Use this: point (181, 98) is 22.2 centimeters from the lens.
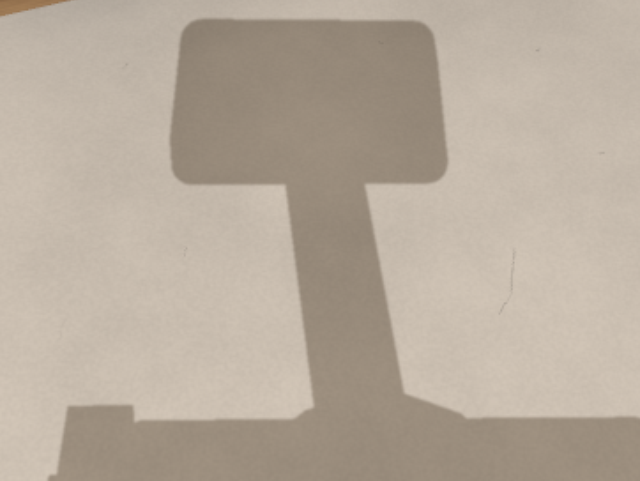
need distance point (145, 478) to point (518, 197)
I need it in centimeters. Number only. 10.1
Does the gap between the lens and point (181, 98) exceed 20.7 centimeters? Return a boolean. True
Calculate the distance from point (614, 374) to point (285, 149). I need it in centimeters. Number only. 8.6
